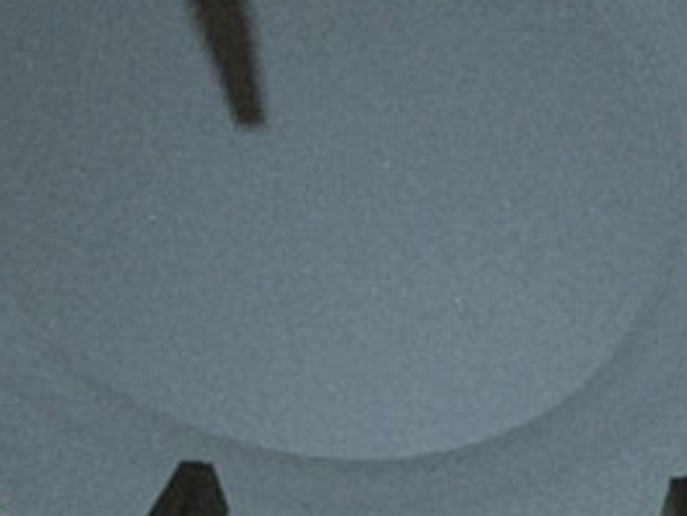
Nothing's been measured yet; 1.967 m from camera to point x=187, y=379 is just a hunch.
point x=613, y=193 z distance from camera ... 0.152 m
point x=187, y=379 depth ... 0.205 m
